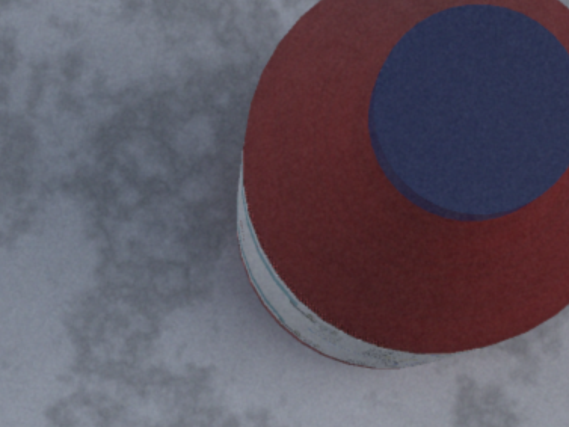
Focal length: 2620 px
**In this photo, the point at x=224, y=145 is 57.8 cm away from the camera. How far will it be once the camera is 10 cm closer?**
47.8 cm

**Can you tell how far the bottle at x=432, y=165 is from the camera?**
37.1 cm

